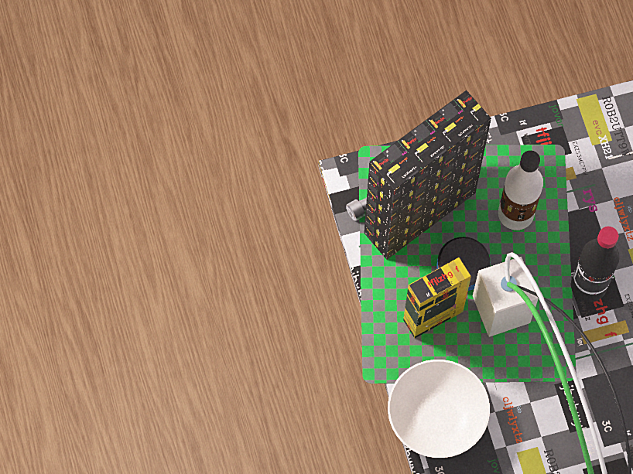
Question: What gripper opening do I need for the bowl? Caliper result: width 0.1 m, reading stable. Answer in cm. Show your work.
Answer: Real size ≈ 10.0 cm (from the question)
There's nothing to calculate: the width is 10.0 cm.
